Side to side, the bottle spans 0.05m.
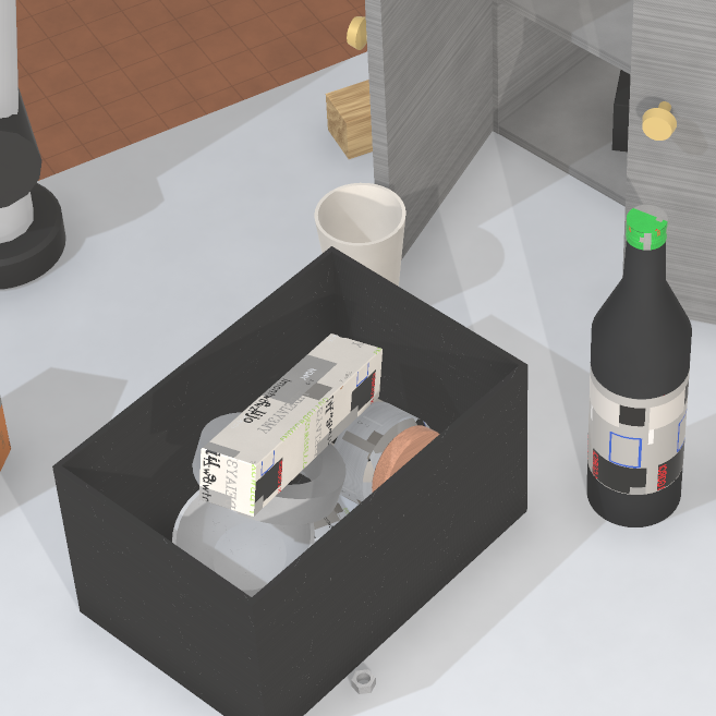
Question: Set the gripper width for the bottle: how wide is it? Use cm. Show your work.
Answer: Real size ≈ 5.0 cm (given)
So the width is 5.0 cm.
